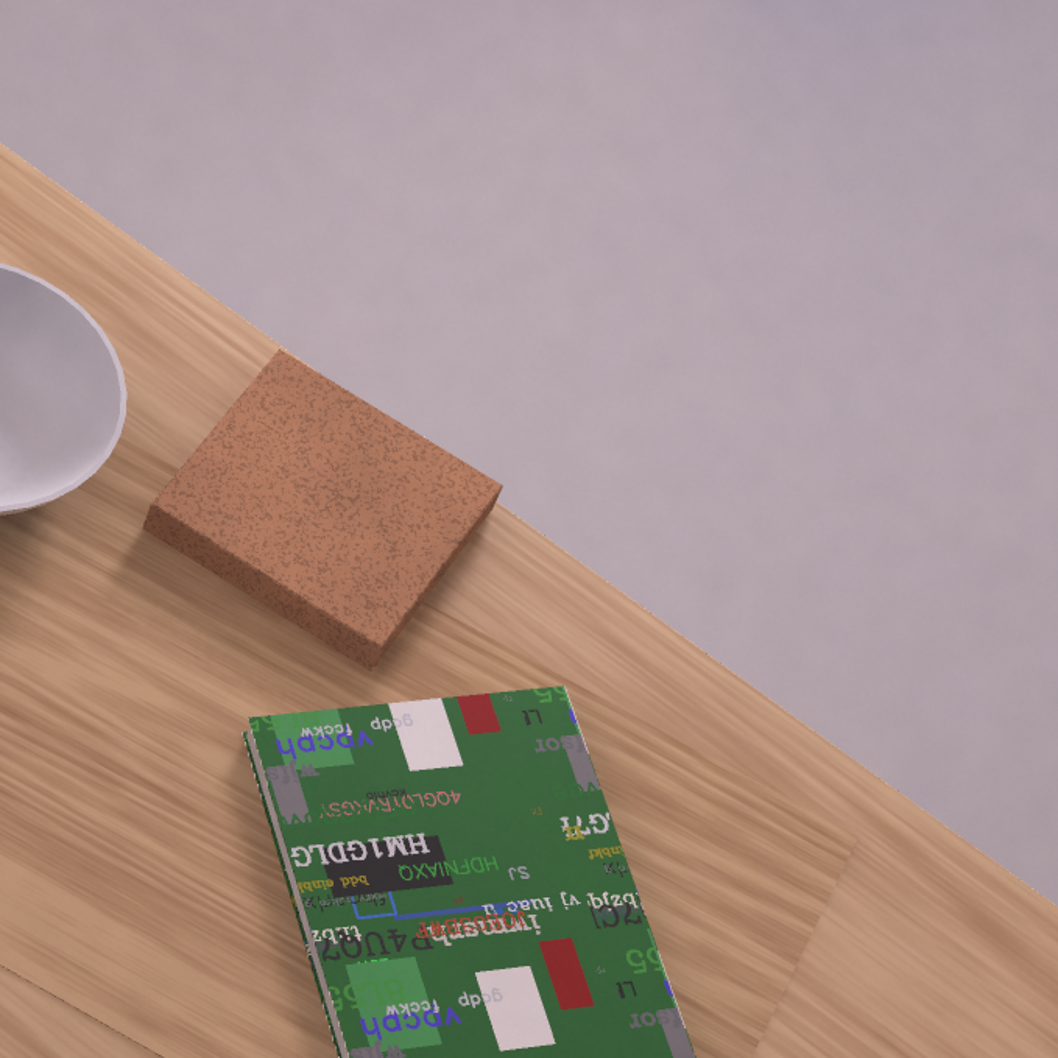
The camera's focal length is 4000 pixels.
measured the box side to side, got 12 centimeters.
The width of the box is 12 centimeters.
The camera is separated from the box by 175 centimeters.
